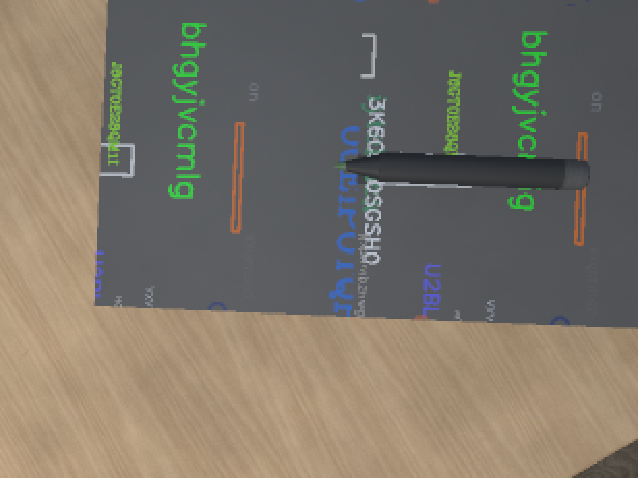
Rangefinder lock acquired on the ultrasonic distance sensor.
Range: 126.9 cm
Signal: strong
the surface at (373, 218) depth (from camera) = 21.1 cm
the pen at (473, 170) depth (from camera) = 20 cm
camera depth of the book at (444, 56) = 21.3 cm
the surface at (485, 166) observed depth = 20 cm
